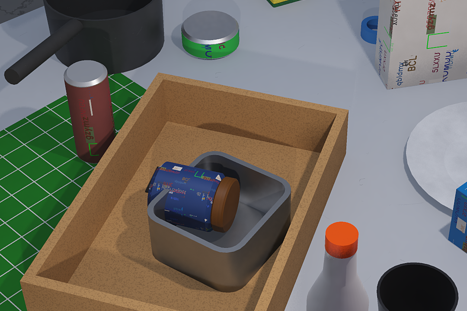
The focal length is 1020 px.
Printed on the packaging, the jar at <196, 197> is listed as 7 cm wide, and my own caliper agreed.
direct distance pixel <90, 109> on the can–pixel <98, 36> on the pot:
19 cm
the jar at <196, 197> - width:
7 cm
